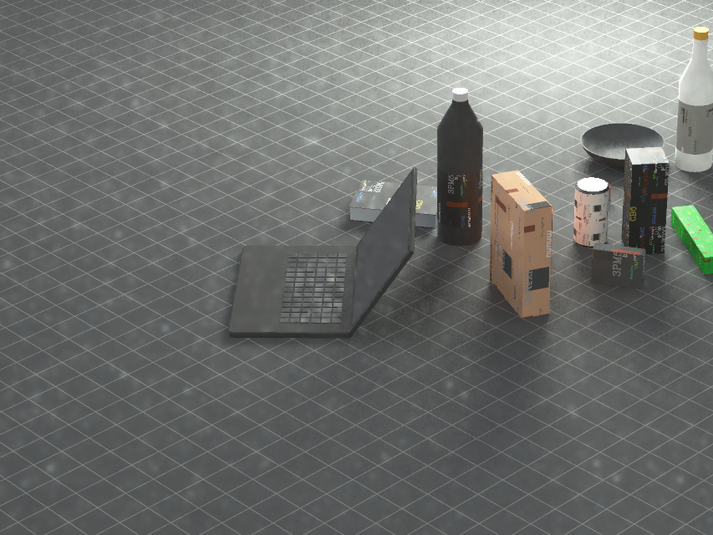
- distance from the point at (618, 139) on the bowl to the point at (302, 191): 0.69 m
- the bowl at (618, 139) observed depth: 4.78 m
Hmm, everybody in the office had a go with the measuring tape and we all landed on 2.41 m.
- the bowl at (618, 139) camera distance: 2.41 m
